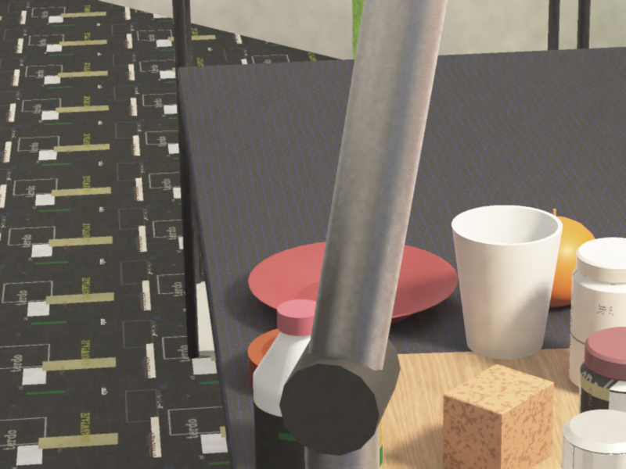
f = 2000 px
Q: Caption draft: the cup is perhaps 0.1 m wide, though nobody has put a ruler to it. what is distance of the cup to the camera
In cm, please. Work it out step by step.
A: True size ≈ 7.3 cm
Opposite edges: (459, 282), (552, 282)
Size in pixels = 552 − 459 = 93 px
Distance = focal length × true size / size in pixels = 2000 × 7.3 / 93 = 157.0 cm
